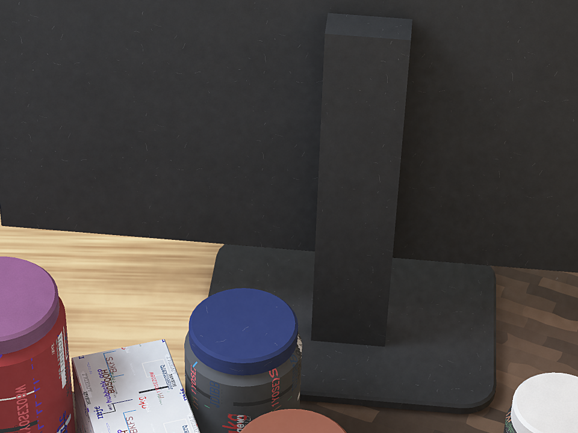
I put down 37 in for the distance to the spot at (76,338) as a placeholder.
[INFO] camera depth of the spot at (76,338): 48.3 in.
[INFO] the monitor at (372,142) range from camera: 43.2 in.
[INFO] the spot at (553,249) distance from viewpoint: 46.3 in.
